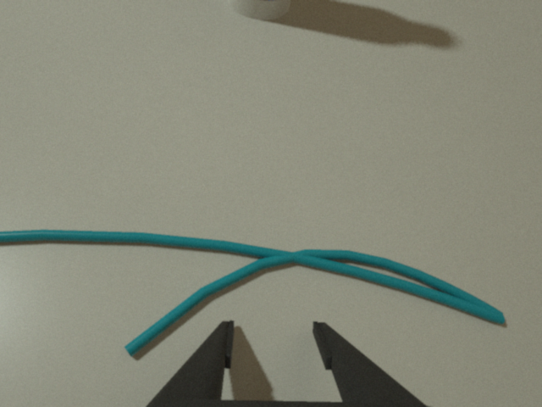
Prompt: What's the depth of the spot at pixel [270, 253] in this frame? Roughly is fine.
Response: 7 in

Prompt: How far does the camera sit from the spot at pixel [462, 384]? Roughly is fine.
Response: 6 in

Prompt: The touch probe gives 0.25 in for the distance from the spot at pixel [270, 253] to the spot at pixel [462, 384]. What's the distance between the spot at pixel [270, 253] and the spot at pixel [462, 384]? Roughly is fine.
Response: About 4 in, going by the photo. Is 0.25 in a typo?

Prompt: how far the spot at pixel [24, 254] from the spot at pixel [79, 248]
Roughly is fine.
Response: 1 in

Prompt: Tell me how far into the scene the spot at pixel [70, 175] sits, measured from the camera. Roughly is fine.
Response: 7 in

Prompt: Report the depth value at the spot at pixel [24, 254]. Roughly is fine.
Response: 6 in

